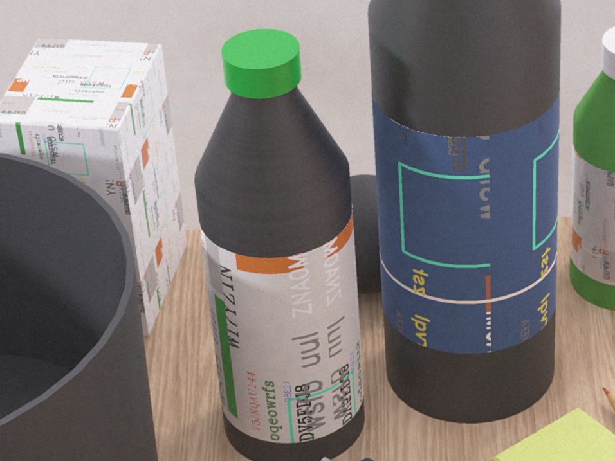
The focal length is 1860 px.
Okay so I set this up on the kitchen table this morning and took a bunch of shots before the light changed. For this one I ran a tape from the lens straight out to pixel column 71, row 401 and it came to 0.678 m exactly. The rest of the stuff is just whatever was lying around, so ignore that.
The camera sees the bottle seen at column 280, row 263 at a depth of 0.728 m.
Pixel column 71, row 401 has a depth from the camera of 0.678 m.
